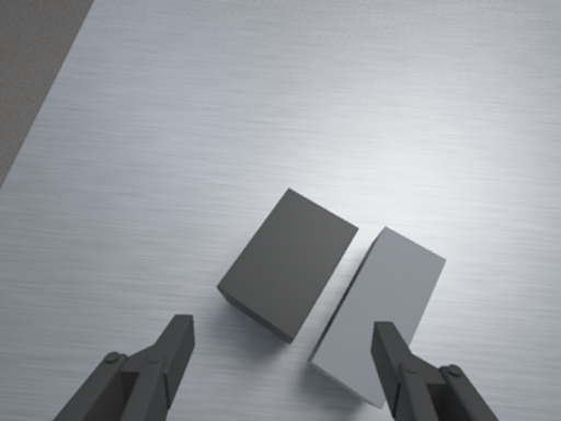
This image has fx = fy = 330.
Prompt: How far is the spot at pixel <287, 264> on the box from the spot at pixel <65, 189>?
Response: about 23.7 cm

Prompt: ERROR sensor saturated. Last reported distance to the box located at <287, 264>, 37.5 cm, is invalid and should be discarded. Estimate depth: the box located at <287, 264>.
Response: about 23.3 cm

